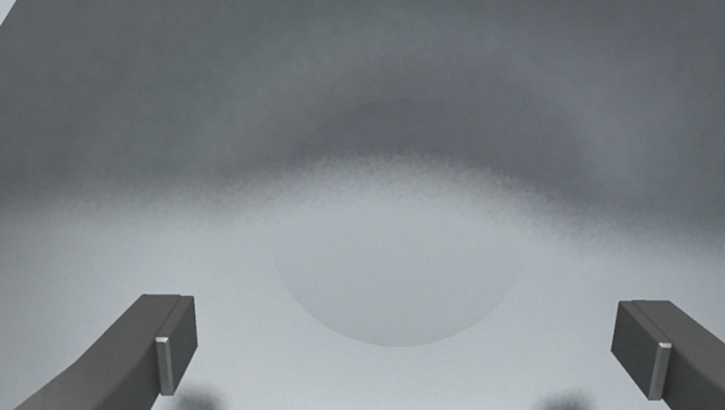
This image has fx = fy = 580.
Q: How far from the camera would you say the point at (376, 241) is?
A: ~16cm
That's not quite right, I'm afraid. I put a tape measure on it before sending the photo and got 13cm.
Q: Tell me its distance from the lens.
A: 13cm
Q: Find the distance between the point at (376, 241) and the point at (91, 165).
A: ~6cm
